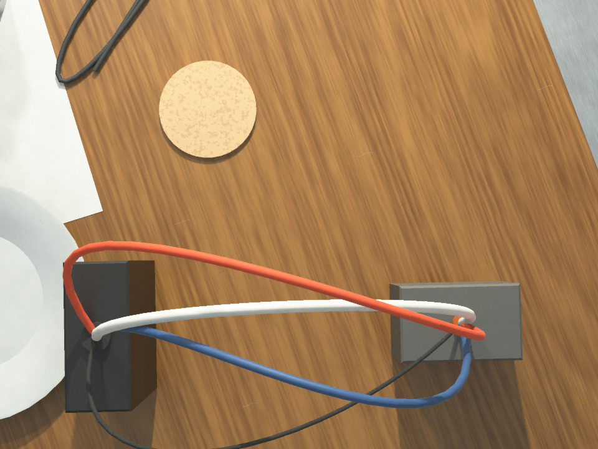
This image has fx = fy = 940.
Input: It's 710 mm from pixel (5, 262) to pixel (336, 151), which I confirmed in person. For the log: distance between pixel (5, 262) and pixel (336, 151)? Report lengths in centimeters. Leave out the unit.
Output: 71
